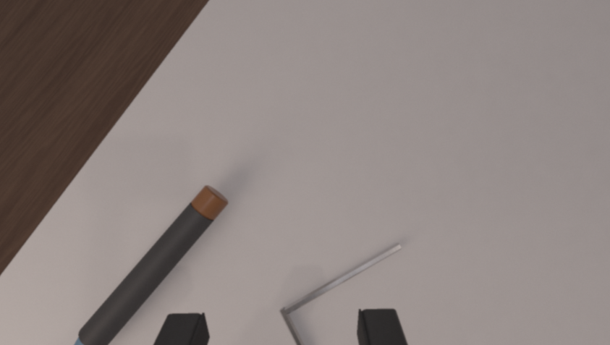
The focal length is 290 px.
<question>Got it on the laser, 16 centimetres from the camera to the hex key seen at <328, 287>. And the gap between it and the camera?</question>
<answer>16 centimetres</answer>
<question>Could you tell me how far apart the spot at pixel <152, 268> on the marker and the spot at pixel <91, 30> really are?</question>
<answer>Approximately 124.2 centimetres</answer>
